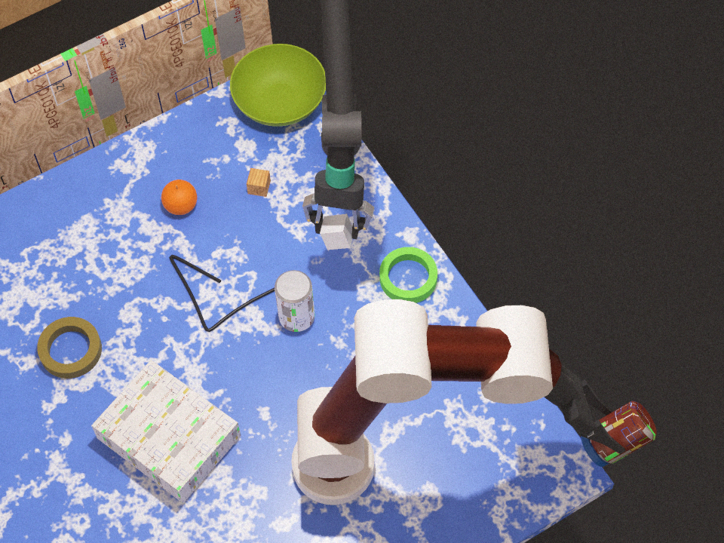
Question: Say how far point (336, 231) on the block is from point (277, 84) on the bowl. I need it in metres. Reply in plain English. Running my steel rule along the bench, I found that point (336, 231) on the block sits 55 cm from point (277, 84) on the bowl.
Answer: I get 0.55 meters.

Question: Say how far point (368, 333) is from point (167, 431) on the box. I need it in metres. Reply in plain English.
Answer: It comes to 0.61 meters.

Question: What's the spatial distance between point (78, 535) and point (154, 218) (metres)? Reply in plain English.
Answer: Straight line: 0.68 meters.

